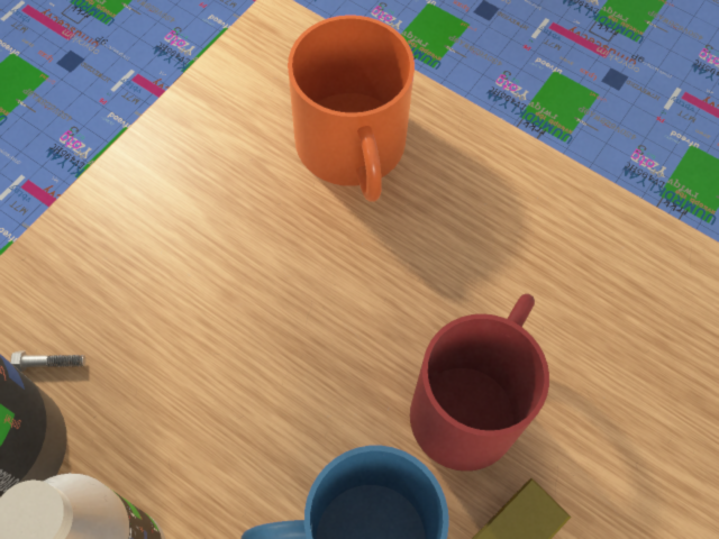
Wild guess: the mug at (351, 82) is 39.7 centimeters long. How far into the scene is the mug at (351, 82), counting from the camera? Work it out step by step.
Physical span ~ 11.8 cm
Endpoints: (336, 183), (357, 16)
Span in pixels = sqrt((357 - 336)**2 + (183 - 16)**2) = 168 px
Focal length ~ 820 px
Depth = focal length * physical span / span in pixels = 820 * 11.8 / 168 = 57.6 cm
